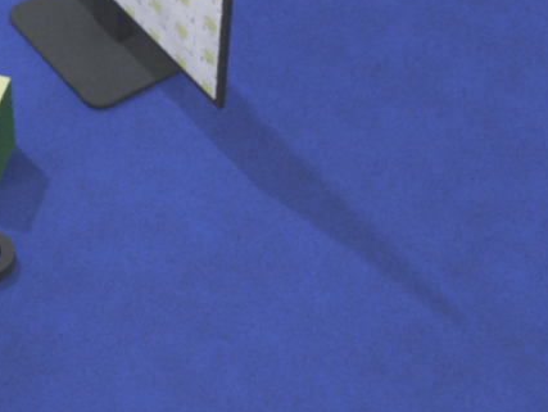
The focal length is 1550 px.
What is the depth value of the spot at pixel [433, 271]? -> roughly 1.8 m
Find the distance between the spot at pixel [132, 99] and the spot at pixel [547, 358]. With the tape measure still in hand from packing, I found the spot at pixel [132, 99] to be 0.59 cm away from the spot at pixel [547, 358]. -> I think there's been a mix-up: it looks like 0.59 m, not 0.59 cm.
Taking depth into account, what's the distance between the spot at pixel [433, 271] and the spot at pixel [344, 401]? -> roughly 0.21 m
